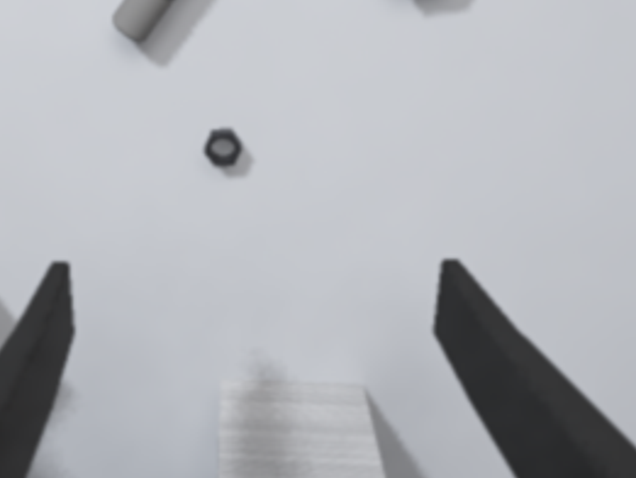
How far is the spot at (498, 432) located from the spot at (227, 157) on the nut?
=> 10.7 centimetres.
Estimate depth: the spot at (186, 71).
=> 19.9 centimetres.
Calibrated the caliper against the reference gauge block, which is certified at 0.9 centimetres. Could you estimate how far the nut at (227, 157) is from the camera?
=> 21 centimetres.
